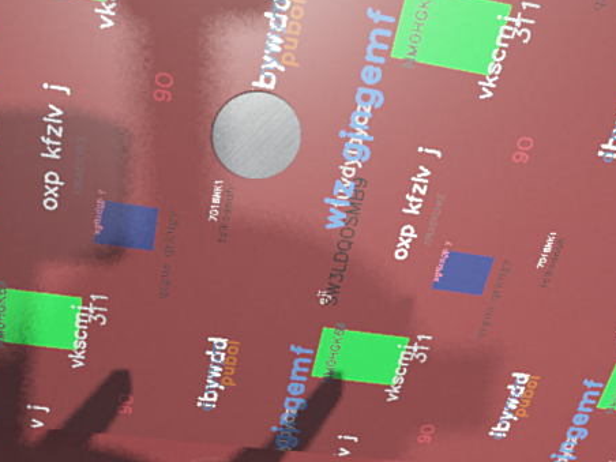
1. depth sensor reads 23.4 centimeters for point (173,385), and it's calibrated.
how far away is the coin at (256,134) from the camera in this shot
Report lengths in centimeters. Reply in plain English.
The z-distance from the camera to the coin at (256,134) is 20.1 centimeters.
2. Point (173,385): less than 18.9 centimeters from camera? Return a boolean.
False
